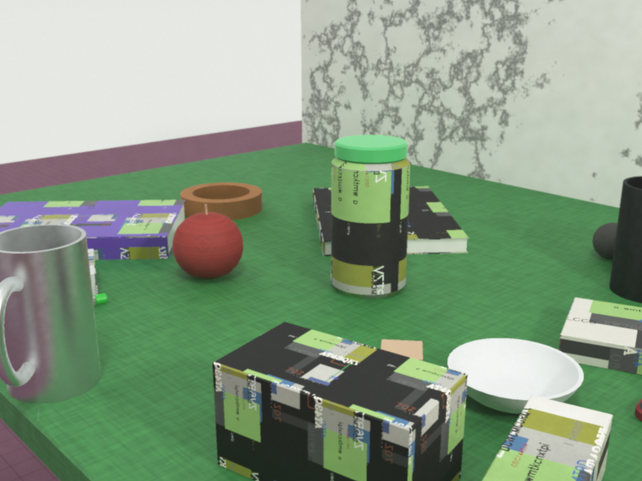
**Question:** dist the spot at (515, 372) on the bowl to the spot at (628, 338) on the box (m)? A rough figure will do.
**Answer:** 0.09 m

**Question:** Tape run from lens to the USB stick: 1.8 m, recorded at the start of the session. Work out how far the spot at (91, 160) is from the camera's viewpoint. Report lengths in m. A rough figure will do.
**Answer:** 4.96 m

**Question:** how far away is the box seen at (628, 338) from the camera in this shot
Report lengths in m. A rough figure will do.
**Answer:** 0.58 m

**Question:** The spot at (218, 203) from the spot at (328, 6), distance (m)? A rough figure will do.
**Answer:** 0.55 m

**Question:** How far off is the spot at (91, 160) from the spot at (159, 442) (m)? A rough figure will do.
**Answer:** 4.73 m

